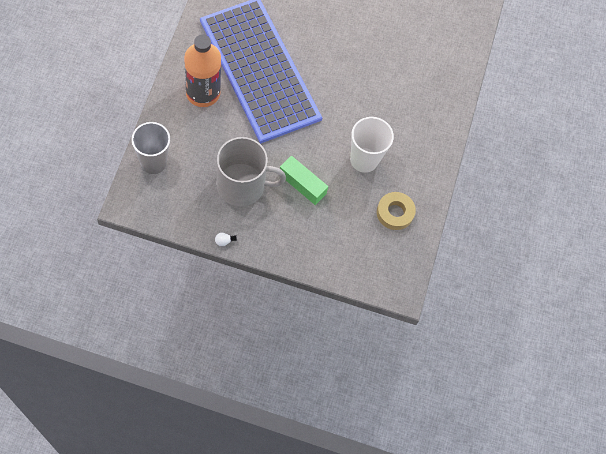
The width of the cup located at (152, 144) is 0.06 m.
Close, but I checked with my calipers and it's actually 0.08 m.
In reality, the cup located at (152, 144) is 0.08 m wide.
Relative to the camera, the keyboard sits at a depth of 2.33 m.
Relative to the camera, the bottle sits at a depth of 2.18 m.
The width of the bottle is 0.08 m.
